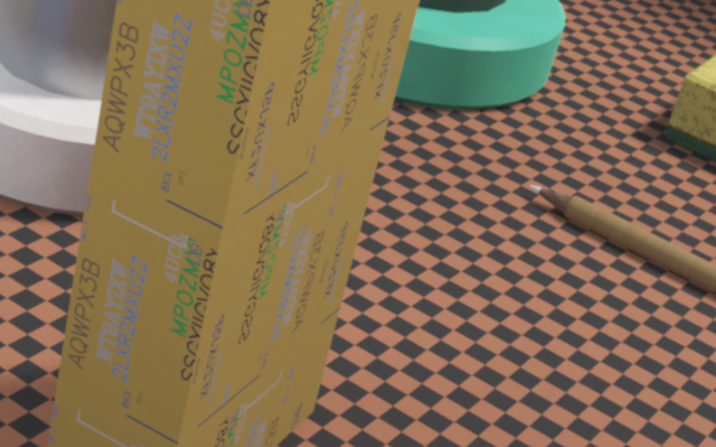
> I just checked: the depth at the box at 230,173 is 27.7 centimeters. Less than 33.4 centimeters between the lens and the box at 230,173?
Yes.
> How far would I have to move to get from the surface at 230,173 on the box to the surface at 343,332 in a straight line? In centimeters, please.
13.9 centimeters.
